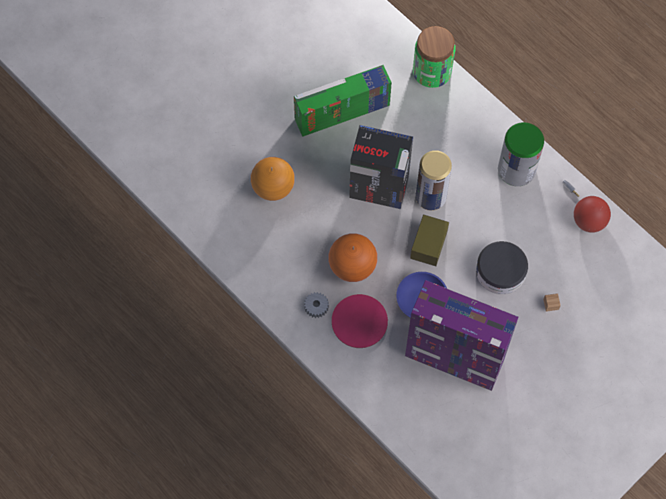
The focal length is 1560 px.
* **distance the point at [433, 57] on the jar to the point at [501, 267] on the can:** 38 centimetres
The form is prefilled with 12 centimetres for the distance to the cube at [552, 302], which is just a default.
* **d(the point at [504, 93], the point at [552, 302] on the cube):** 107 centimetres
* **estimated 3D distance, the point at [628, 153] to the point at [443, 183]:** 106 centimetres
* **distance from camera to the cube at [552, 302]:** 258 centimetres
